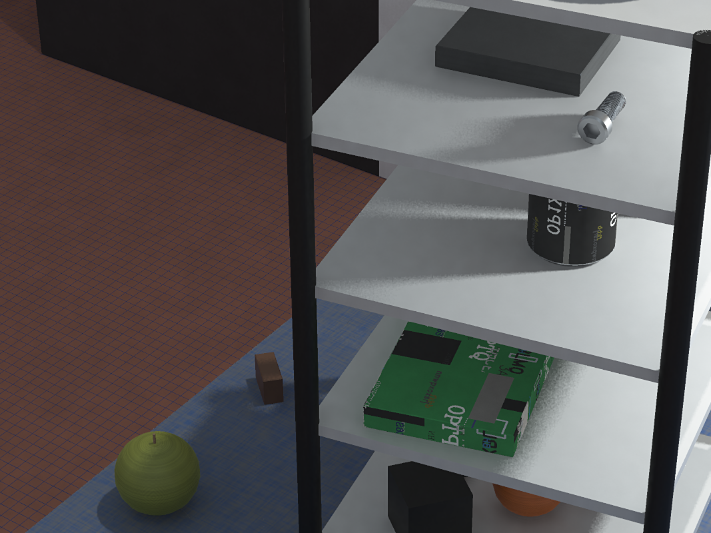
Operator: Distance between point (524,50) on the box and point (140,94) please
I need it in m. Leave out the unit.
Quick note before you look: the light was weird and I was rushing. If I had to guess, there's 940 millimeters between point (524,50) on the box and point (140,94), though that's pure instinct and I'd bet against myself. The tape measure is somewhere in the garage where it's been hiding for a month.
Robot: 2.25
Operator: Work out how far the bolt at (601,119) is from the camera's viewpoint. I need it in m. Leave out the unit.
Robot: 1.48
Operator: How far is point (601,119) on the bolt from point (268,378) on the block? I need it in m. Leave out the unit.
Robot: 0.58
